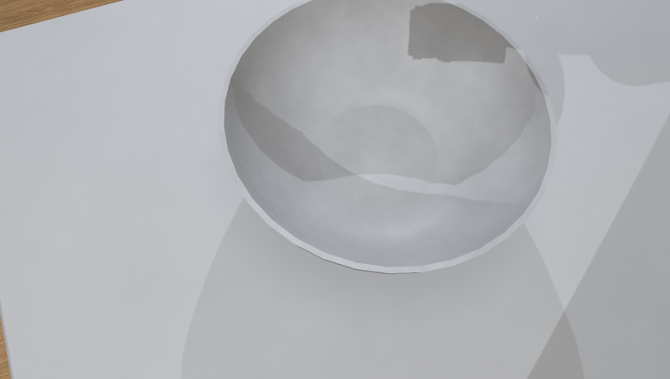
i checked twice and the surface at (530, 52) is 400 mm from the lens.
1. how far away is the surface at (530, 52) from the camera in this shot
400 mm
